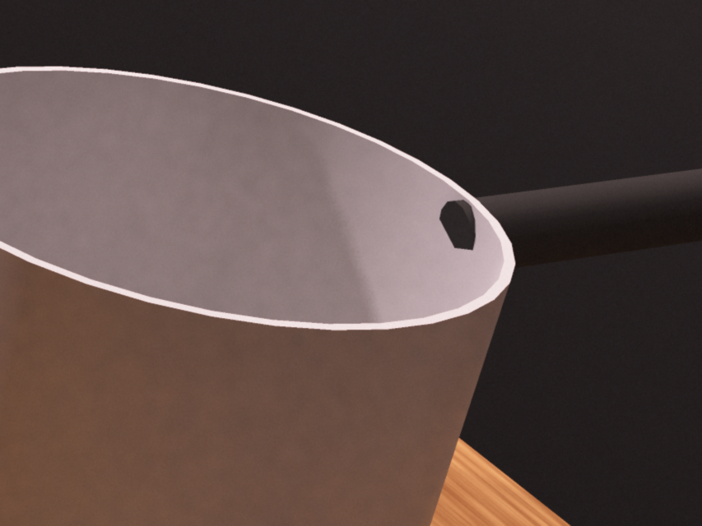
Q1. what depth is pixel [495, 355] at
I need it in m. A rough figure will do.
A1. 1.11 m

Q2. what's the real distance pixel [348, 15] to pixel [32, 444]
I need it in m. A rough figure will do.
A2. 0.74 m

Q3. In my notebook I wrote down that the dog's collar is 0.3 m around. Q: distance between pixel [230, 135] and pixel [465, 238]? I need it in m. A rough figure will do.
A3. 0.09 m

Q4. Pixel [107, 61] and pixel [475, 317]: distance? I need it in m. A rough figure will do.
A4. 0.93 m

